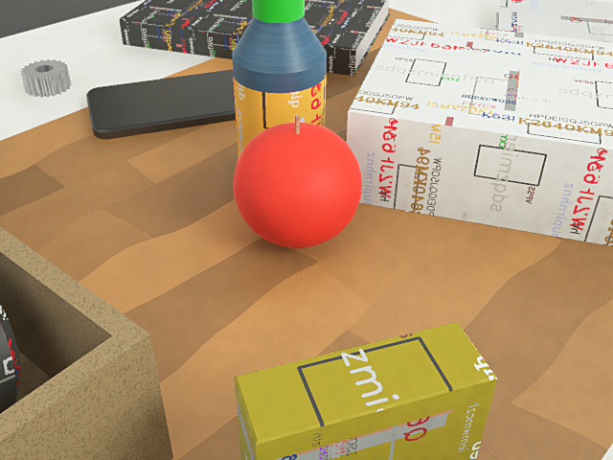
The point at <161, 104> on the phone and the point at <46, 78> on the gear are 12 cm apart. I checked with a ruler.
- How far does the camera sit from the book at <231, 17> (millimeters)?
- The camera is 746 mm from the book at <231, 17>.
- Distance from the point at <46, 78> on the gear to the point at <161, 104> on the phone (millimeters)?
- From what you told me, 120 mm.
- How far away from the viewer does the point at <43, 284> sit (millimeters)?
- 316 mm from the camera.
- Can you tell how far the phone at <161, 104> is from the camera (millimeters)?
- That's 626 mm.
